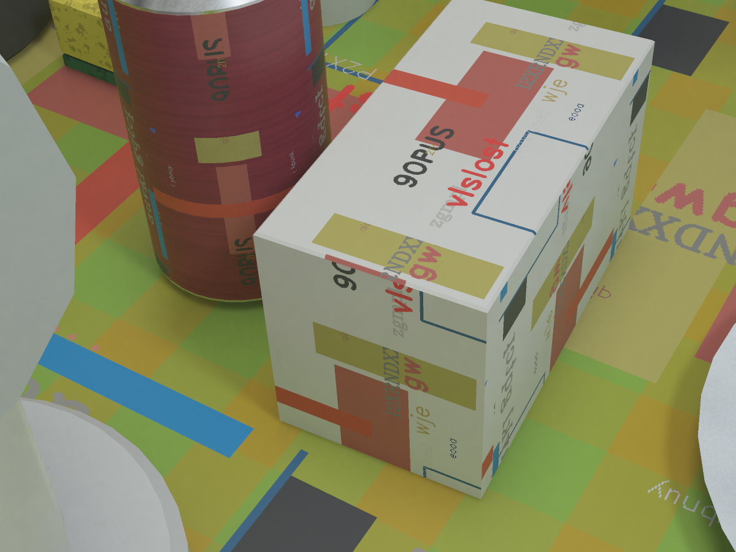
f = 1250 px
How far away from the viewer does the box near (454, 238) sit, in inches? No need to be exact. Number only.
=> 13
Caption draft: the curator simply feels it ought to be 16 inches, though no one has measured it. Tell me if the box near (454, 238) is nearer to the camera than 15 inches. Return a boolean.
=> true
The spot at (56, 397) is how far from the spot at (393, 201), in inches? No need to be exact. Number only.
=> 5
